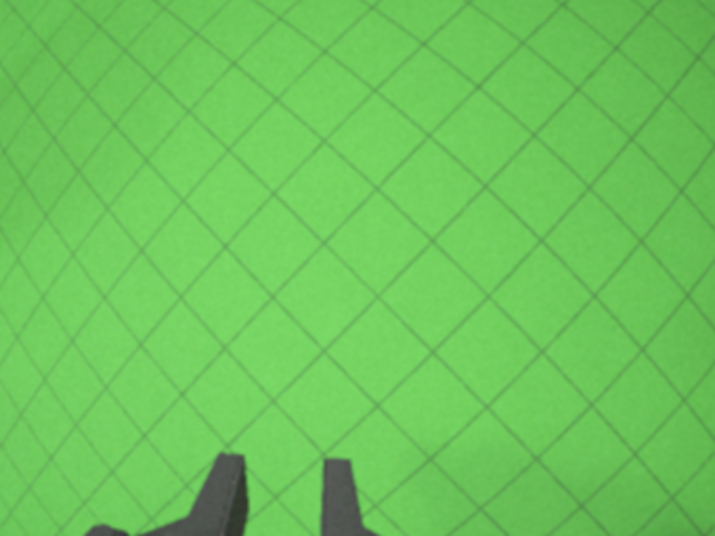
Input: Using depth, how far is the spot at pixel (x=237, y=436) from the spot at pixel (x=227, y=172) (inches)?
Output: The spot at pixel (x=237, y=436) and the spot at pixel (x=227, y=172) are 3.7 inches apart.
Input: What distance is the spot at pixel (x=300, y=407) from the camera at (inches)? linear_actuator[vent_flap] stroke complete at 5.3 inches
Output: The spot at pixel (x=300, y=407) has a depth from the camera of 6.4 inches.
